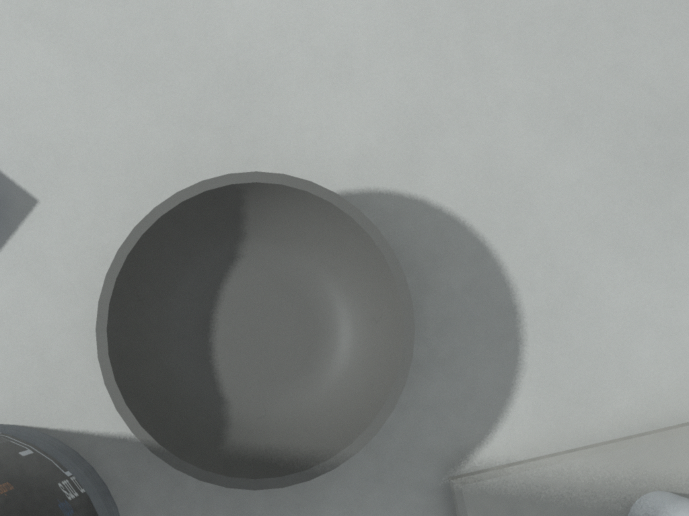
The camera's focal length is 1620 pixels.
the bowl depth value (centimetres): 46.6
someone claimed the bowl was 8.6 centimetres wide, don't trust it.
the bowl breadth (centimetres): 8.7
